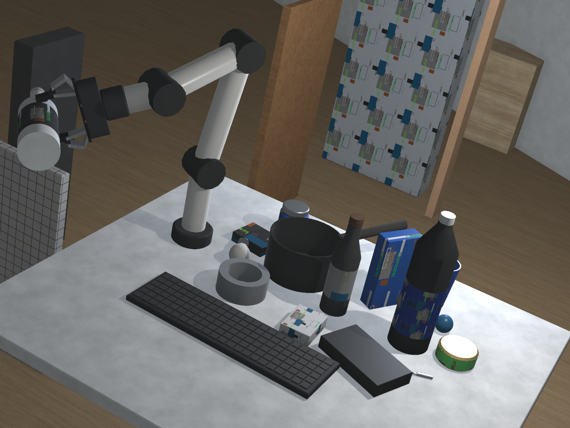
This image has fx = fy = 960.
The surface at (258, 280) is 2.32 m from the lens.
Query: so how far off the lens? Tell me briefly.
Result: The surface at (258, 280) is at a depth of 2.32 m.
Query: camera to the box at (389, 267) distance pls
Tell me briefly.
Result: The distance between the lens and the box at (389, 267) is 2.3 m.
